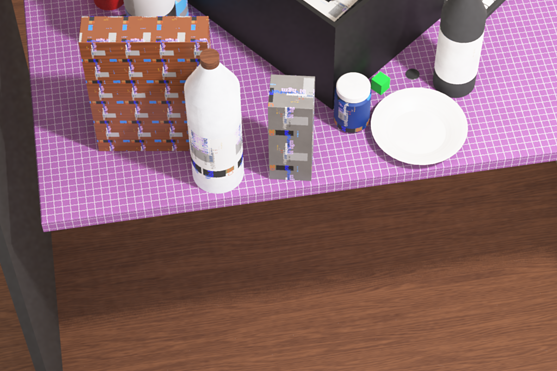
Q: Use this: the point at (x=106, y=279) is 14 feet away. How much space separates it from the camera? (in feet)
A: The range from the camera to the point at (x=106, y=279) is 14 feet.
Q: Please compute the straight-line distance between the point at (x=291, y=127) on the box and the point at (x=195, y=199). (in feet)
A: In the real scene, the point at (x=291, y=127) on the box and the point at (x=195, y=199) are separated by 1 foot, point to point.
